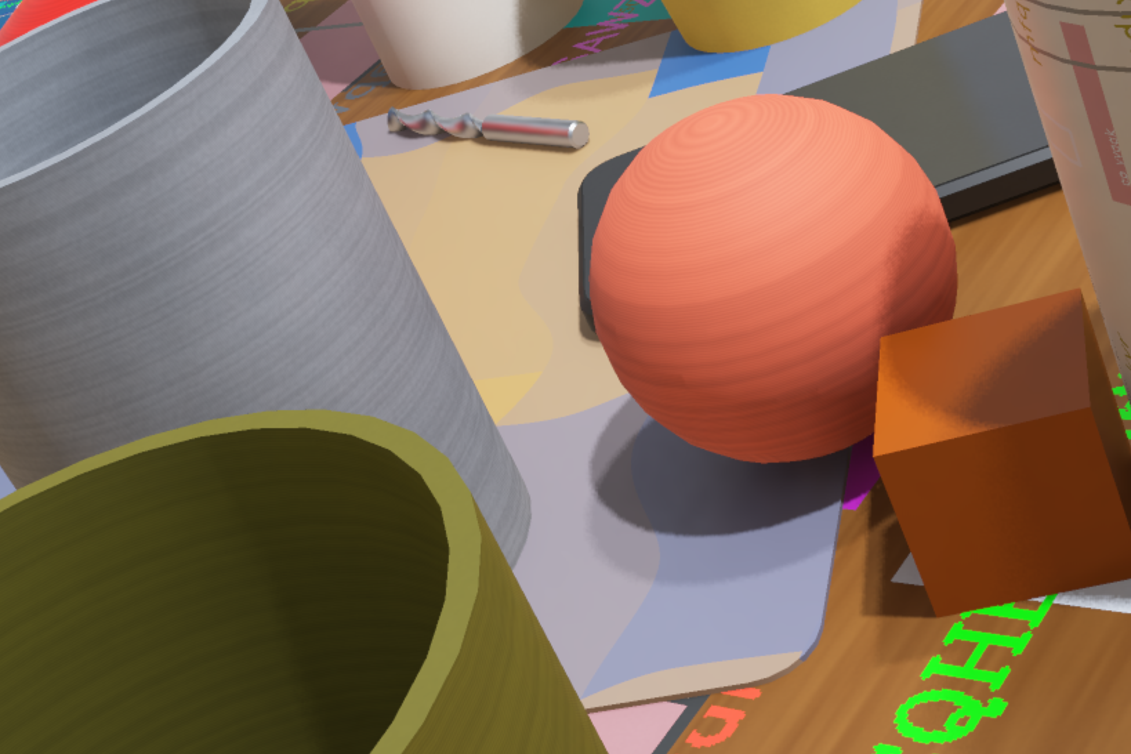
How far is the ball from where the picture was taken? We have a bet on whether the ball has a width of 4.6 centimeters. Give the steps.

Physical span ≈ 4.9 cm
Opposite edges: (622, 173), (879, 351)
Span in the image = √((879 − 622)² + (351 − 173)²) = 313 px
Focal length ≈ 2030 px
Depth = focal length × physical span / span in the image = 2030 × 4.9 / 313 = 31.8 cm
